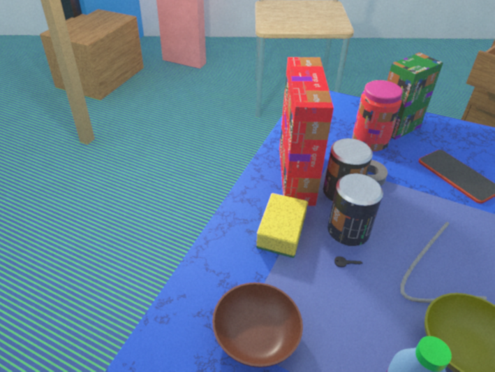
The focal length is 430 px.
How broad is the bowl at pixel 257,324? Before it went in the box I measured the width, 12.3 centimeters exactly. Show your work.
Actual span: about 12.3 cm (your figure)
Answer: 12.3 cm
